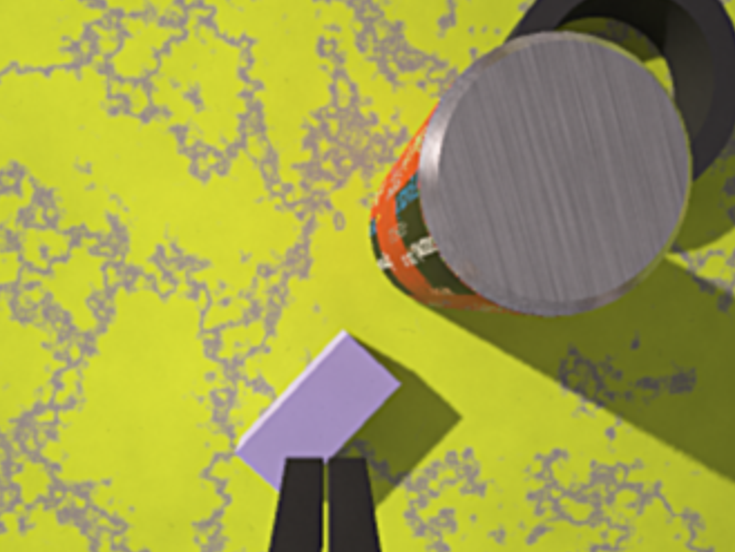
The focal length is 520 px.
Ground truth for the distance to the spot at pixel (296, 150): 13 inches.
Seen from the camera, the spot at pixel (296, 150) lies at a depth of 13 inches.
